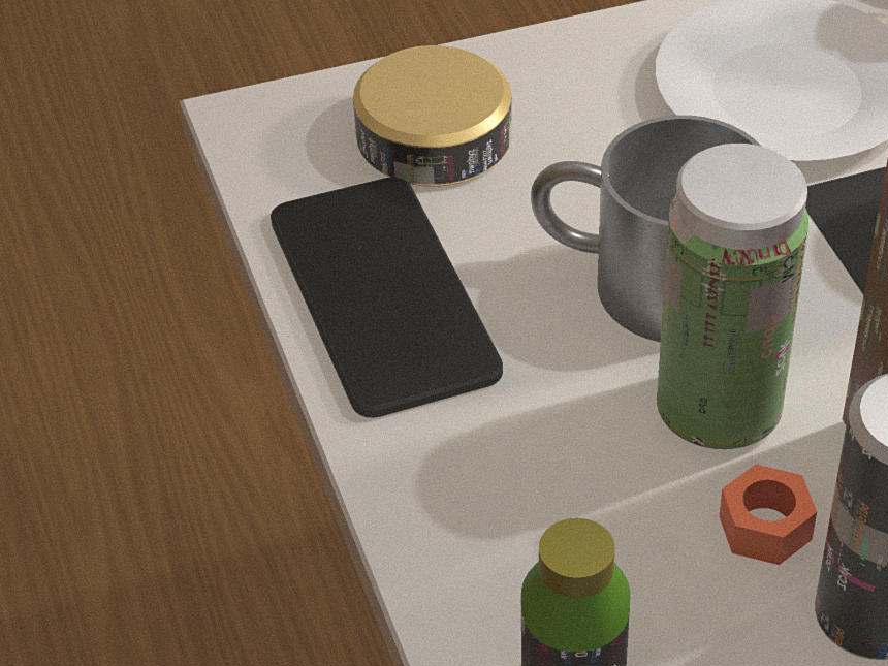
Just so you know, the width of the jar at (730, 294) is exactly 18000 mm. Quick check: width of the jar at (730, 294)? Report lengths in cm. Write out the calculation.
18000 mm can't be right, so I'll go by the picture.
Depth ≈ 87.0 cm
Endpoints: (664, 291), (797, 300)
Span in pixels = √((797 - 664)² + (300 - 291)²) = 133 px
Focal length ≈ 1950 px
Actual span = depth · span in pixels / focal length = 87.0 · 133 / 1950 = 5.9 cm
